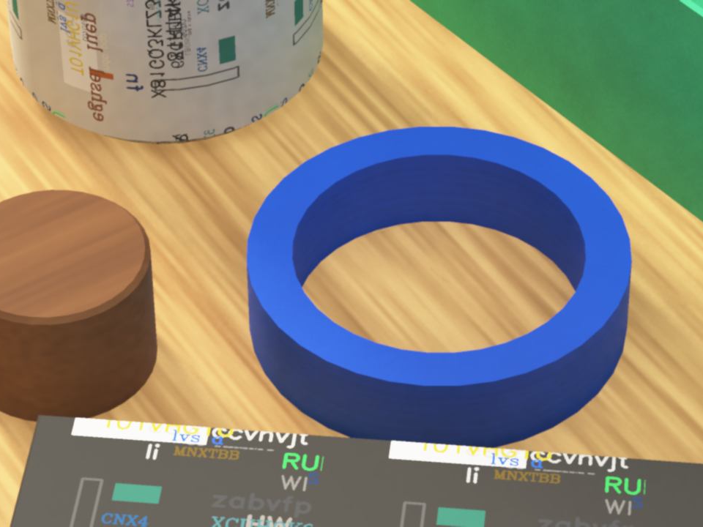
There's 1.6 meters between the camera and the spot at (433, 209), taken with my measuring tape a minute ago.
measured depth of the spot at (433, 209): 1.6 meters
